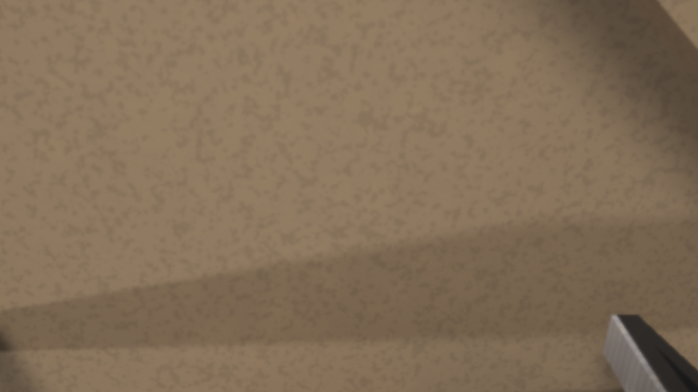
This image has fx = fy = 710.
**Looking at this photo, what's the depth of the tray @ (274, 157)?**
The camera sees the tray @ (274, 157) at a depth of 92 mm.

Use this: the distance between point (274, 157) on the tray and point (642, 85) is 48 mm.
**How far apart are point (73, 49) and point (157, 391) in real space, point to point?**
Straight-line distance, point (73, 49) to point (157, 391): 56 mm.

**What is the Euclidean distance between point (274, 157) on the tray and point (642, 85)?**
The distance from point (274, 157) on the tray to point (642, 85) is 48 mm.

